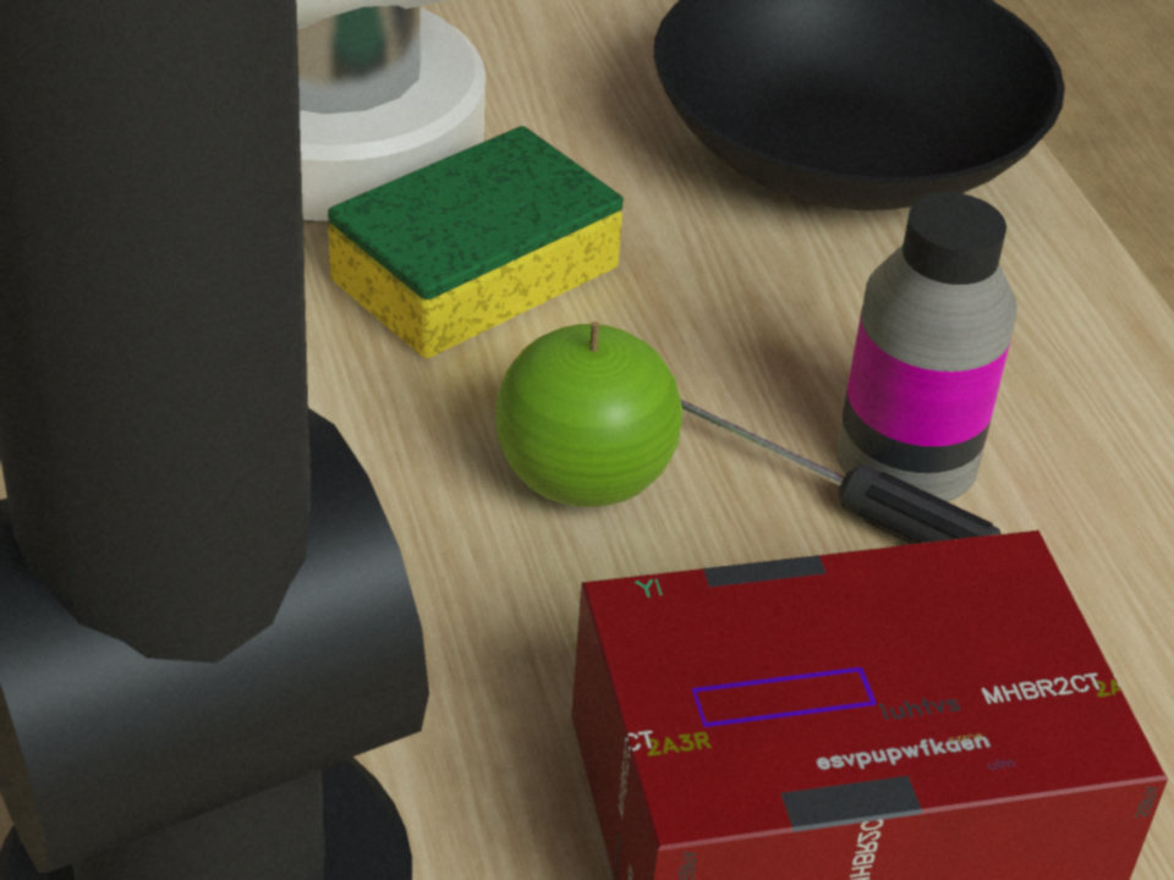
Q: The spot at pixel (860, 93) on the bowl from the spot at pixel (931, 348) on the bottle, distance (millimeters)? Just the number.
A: 248
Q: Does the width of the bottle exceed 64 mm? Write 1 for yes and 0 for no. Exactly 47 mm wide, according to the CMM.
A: 0
